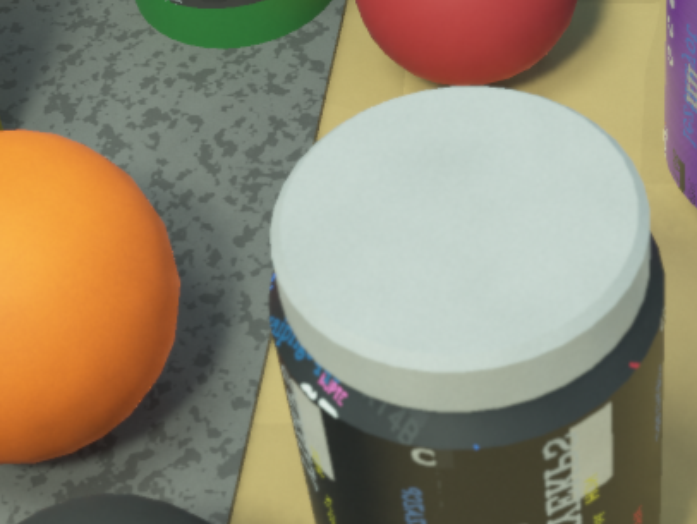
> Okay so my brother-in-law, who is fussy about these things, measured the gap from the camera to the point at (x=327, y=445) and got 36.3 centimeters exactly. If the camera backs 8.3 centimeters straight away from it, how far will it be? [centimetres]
44.6 centimeters
